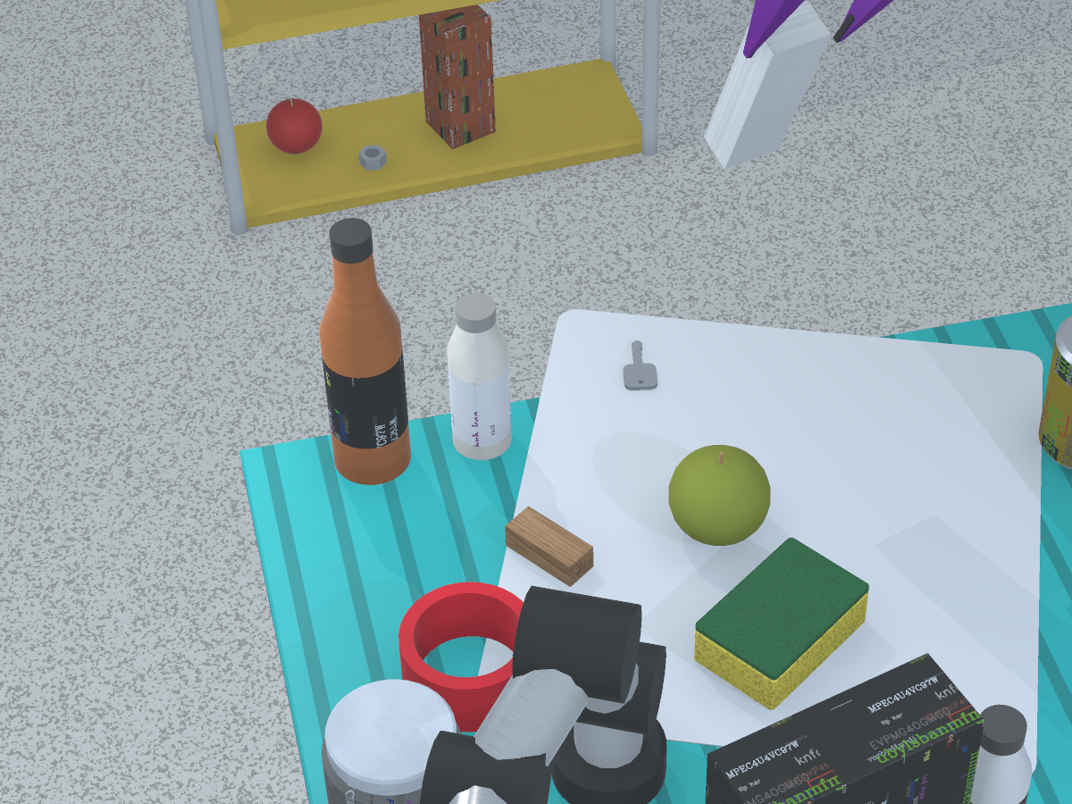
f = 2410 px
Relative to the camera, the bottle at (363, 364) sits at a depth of 176 centimetres.
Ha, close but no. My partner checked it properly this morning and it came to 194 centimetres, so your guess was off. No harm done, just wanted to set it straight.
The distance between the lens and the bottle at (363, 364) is 194 centimetres.
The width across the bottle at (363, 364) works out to 7 centimetres.
